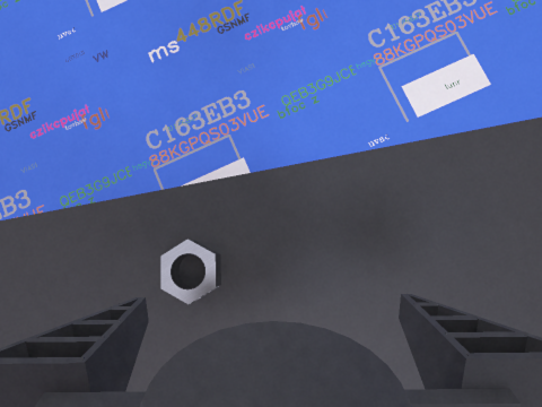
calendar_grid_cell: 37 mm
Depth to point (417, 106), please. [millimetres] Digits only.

250

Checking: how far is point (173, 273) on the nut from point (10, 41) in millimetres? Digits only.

201

